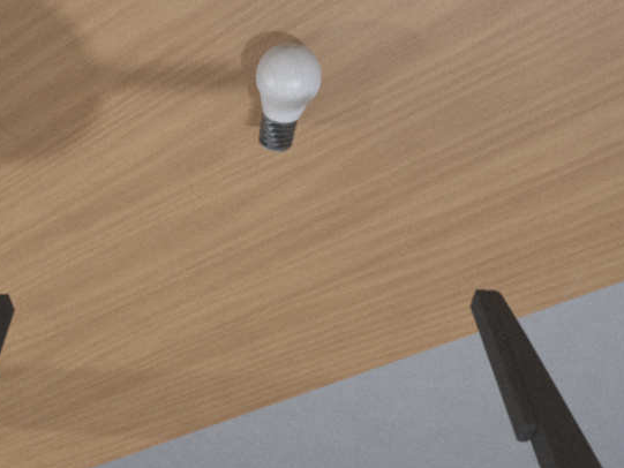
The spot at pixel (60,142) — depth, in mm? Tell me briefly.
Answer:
Roughly 220 mm from the viewpoint.
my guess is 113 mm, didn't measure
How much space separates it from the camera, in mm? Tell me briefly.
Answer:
Depth: 220 mm.
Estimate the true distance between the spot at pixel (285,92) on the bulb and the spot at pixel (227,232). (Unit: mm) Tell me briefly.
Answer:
They're about 79 mm apart.
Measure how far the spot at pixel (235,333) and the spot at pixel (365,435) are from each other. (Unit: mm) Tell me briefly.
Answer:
Approximately 1737 mm.
